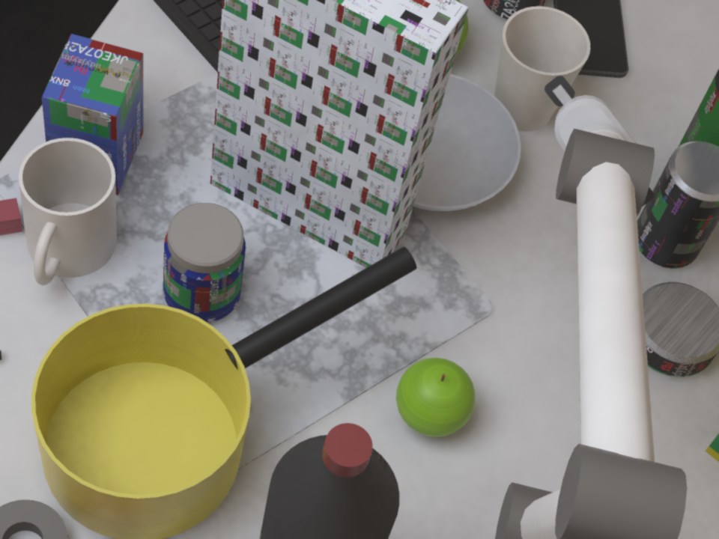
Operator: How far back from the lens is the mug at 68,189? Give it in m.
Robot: 1.32 meters from the camera.
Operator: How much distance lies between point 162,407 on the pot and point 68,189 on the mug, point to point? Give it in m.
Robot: Around 0.23 meters, point to point.
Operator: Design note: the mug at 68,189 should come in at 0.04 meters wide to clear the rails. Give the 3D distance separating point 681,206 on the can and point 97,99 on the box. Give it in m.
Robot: The distance is about 0.52 meters.
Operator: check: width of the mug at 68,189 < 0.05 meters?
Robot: Nope.
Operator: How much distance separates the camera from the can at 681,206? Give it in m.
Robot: It's 1.31 meters away.
